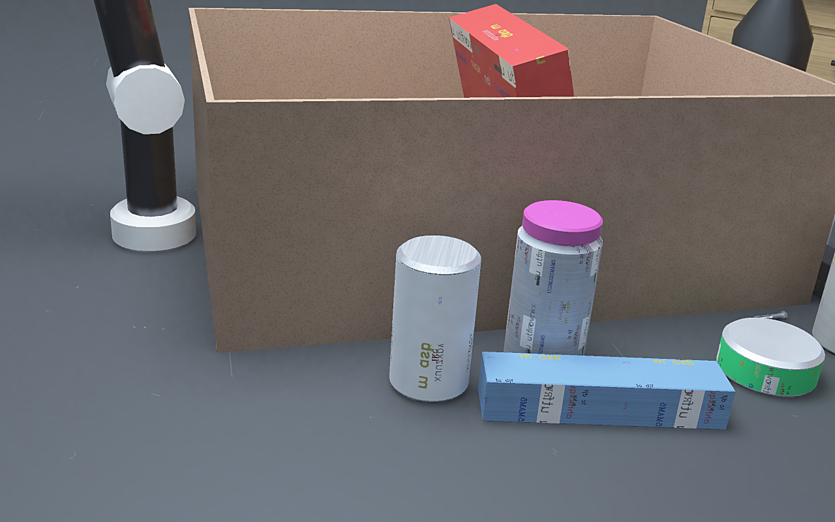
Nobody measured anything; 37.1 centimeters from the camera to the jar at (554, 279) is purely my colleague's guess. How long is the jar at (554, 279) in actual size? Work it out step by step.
Distance ≈ 73.0 cm
Opposite edges: (546, 353), (564, 201)
Apparent size = √((564 − 546)² + (353 − 201)²) = 153 px
Focal length ≈ 880 px
Actual size = distance × apparent size ÷ focal length = 73.0 × 153 ÷ 880 = 12.7 cm
